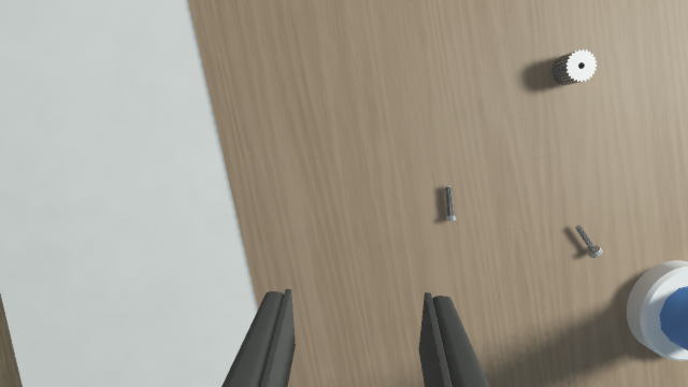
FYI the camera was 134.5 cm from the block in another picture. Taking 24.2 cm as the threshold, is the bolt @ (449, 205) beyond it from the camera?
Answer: yes
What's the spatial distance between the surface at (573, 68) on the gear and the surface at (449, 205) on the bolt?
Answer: Close to 14.9 cm.
